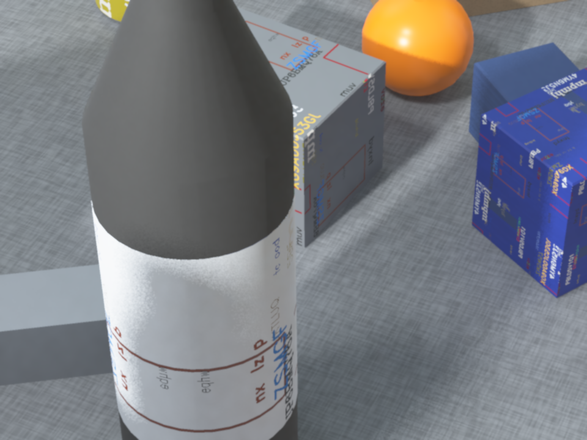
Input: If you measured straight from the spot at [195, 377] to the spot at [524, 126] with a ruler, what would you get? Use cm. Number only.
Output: 22.9
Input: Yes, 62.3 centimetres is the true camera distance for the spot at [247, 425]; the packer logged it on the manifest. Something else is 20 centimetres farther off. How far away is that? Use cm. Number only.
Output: 82.3
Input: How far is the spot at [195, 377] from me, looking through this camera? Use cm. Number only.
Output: 59.8
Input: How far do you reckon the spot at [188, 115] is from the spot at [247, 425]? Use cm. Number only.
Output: 15.3
